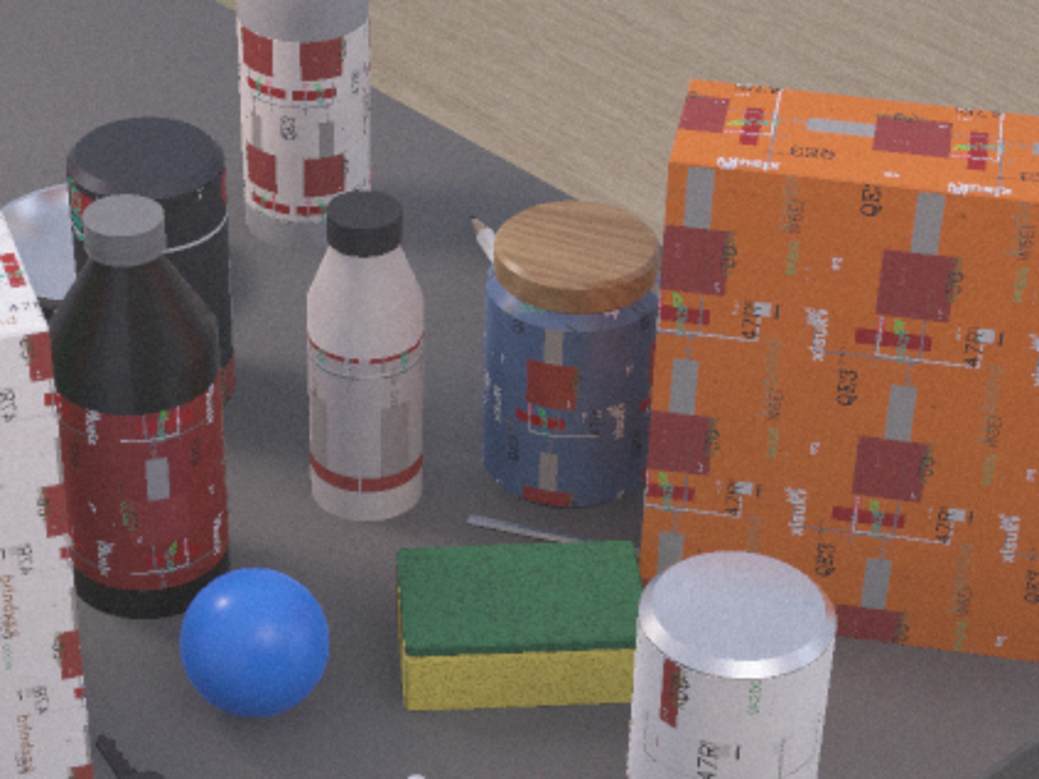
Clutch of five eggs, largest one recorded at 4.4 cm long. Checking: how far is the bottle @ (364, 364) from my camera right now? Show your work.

Actual size ≈ 4.6 cm
Edge pixels: (308, 355), (421, 355)
Size in the image = 421 - 308 = 113 px
Focal length ≈ 2670 px
Depth = focal length * actual size / size in the image = 2670 * 4.6 / 113 = 108.7 cm
